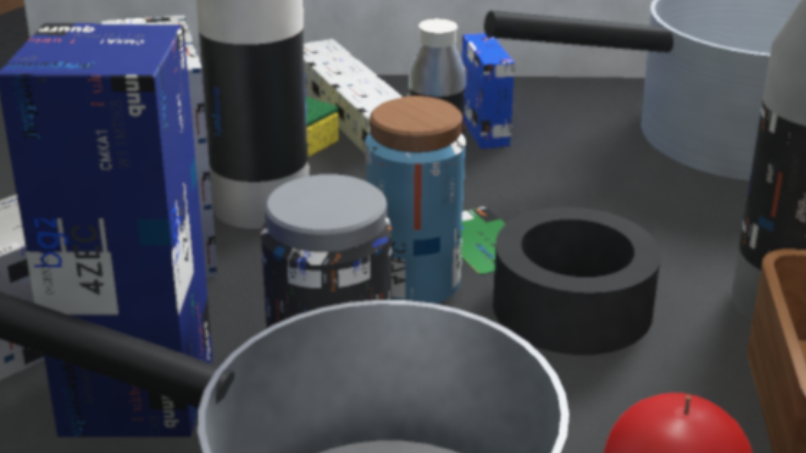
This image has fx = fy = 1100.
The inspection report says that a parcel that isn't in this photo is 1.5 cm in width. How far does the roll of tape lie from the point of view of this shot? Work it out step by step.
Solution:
True span ~ 10.6 cm
Opposite edges: (493, 276), (657, 285)
Span in pixels = sqrt((657 - 493)**2 + (285 - 276)**2) = 164 px
Distance = focal length * true span / span in pixels = 1100 * 10.6 / 164 = 71.1 cm
